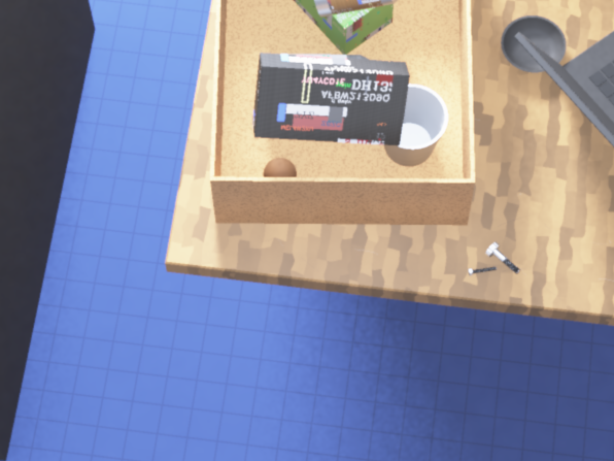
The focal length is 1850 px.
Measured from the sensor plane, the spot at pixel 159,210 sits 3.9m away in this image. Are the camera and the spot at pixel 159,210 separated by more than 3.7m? yes
